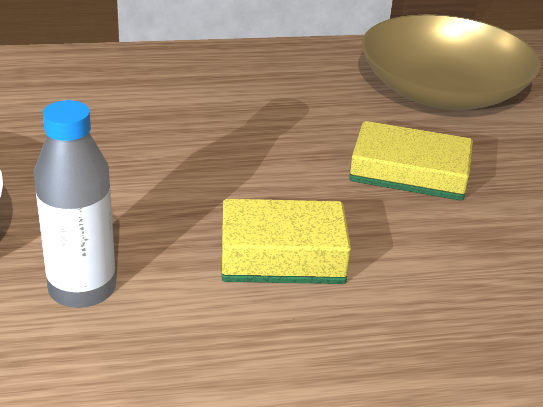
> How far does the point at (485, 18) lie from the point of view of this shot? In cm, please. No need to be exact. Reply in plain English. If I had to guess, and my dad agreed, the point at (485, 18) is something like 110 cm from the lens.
262 cm.
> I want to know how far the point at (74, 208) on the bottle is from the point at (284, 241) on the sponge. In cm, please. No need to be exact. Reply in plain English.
The distance is about 16 cm.
